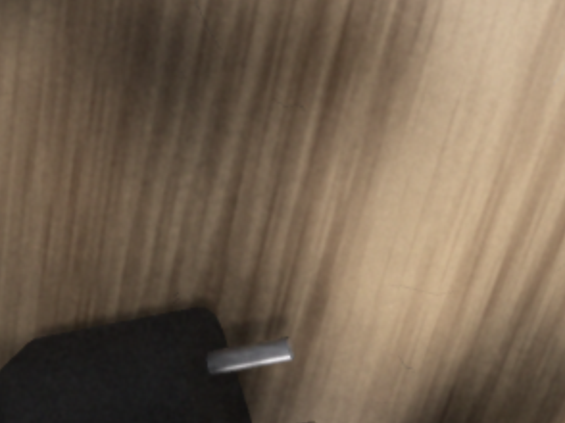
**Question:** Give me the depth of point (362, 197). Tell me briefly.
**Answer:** I'd estimate 11.8 cm.

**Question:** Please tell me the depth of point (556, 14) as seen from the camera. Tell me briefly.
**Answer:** 10.3 cm from the camera.

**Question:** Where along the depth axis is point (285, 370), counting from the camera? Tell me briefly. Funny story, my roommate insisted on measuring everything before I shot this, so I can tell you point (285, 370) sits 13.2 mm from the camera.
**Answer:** I think there's been a mix-up: it looks like 13.2 cm, not 13.2 mm.

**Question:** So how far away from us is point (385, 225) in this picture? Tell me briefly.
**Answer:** Its depth is about 11.9 cm.

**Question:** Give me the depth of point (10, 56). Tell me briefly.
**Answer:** Approximately 11.9 cm.

